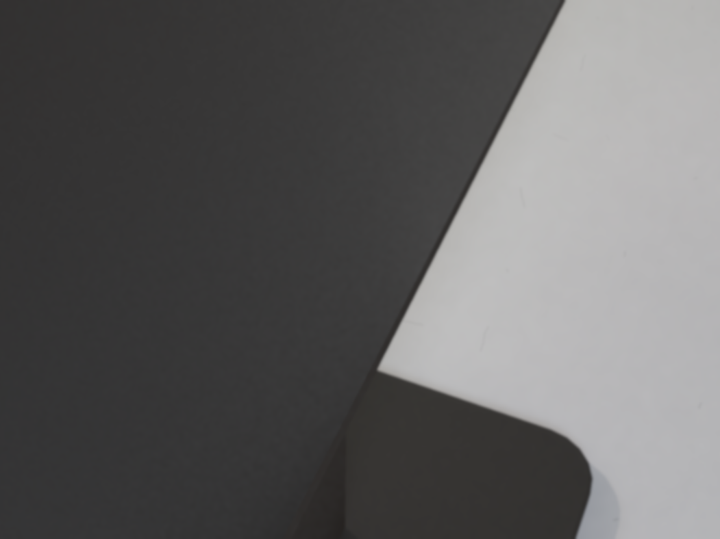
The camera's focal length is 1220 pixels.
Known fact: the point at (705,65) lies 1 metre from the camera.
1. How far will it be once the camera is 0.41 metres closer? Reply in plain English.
Going by the figure you gave, it's 0.59 metres.
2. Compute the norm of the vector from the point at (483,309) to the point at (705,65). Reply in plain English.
I get 0.333 metres.
